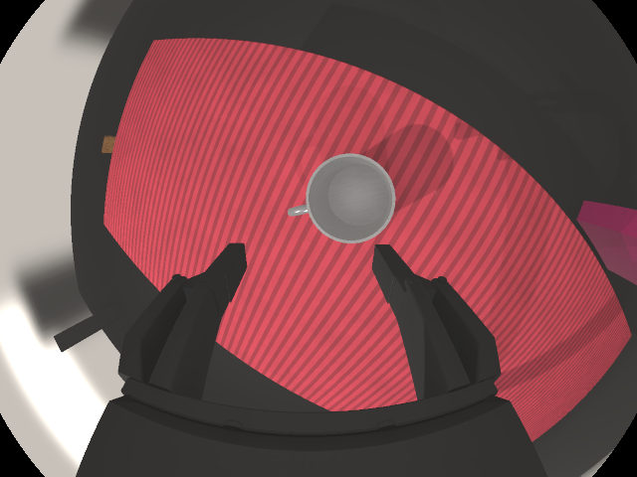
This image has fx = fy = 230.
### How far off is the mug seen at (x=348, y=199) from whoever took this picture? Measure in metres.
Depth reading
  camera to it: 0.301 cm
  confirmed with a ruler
Roughly 0.301 m. The 0.301 cm figure must have the wrong number or unit.

